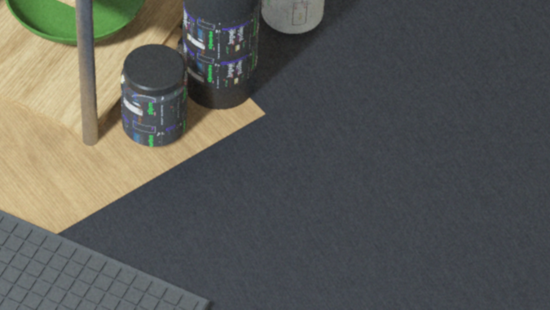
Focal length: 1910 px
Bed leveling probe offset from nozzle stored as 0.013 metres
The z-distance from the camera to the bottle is 2.16 metres.
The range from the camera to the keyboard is 2.13 metres.
